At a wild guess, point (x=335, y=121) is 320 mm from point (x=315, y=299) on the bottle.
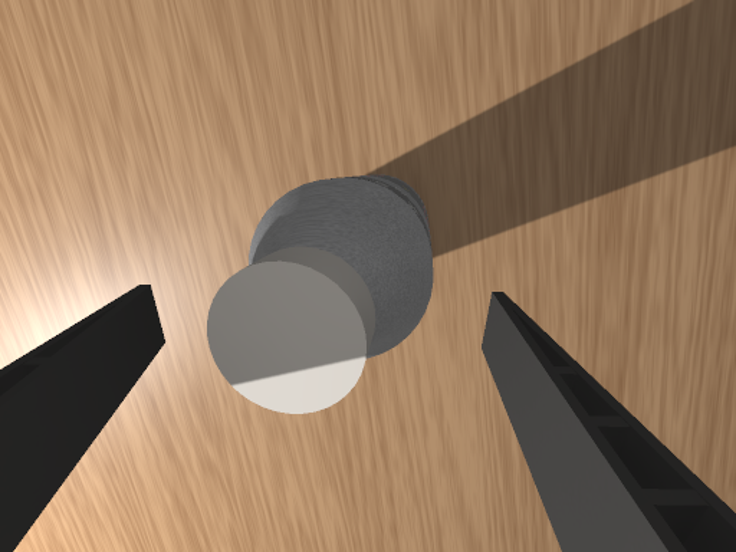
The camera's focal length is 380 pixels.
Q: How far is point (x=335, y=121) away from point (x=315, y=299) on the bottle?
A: 157 mm
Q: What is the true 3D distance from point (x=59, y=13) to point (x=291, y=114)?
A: 136 mm
